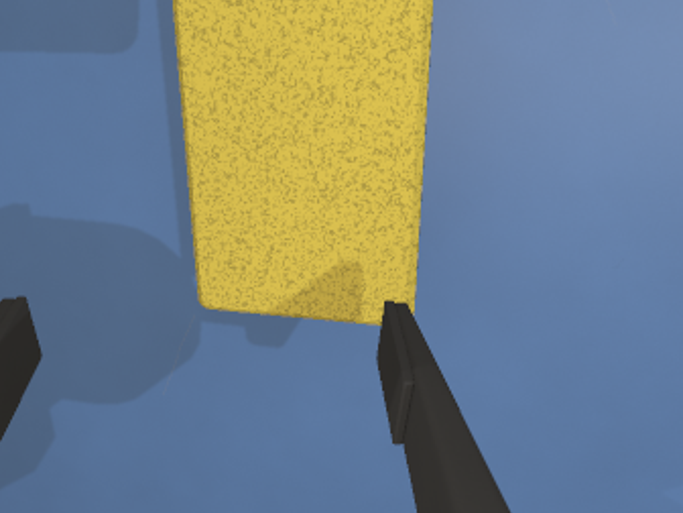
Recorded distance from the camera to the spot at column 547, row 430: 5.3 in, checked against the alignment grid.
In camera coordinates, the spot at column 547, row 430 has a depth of 5.3 in.
